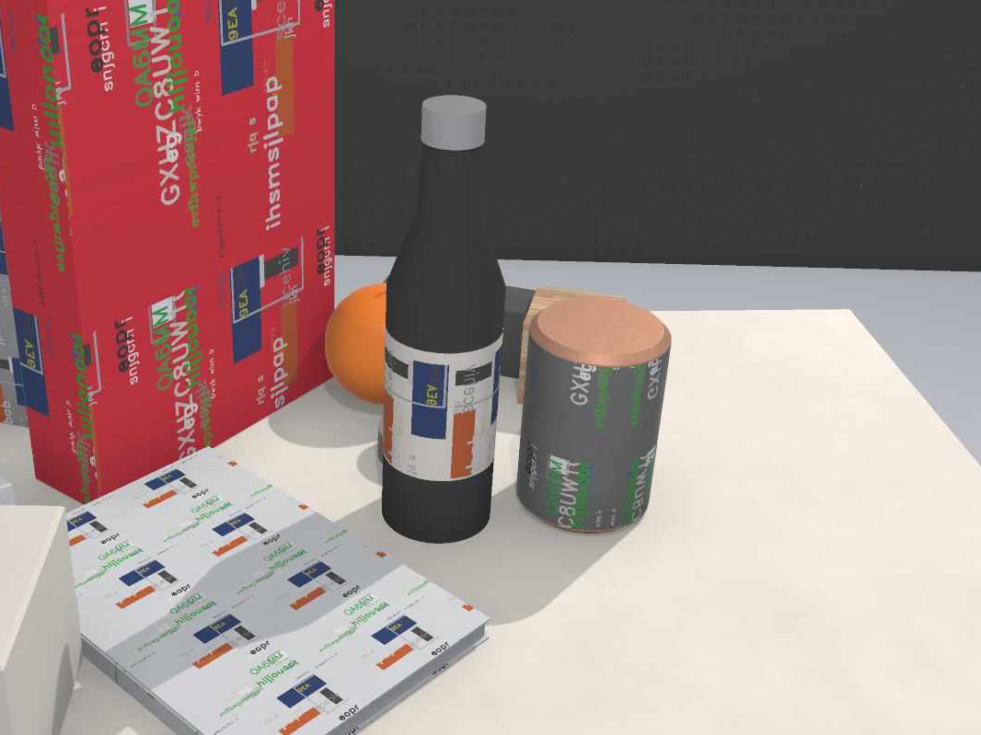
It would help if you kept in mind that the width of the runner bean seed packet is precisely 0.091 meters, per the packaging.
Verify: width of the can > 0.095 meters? No.
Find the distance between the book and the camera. 0.625 meters.
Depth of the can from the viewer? 0.664 meters.
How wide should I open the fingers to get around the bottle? The bottle: about 0.058 meters.
